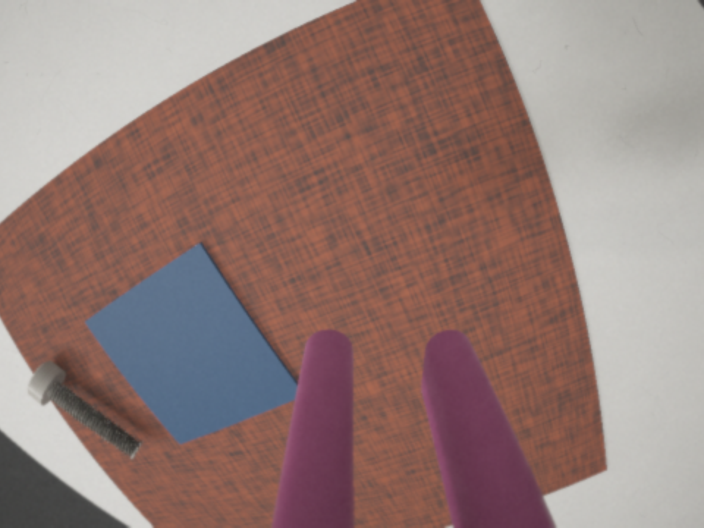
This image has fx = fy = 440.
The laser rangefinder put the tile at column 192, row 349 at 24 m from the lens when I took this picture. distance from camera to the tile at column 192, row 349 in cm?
Roughly 23.9 cm. The 24 m figure must have the wrong number or unit.
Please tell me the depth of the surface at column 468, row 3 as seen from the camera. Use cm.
17.5 cm.
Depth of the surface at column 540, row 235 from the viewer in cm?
20.8 cm.
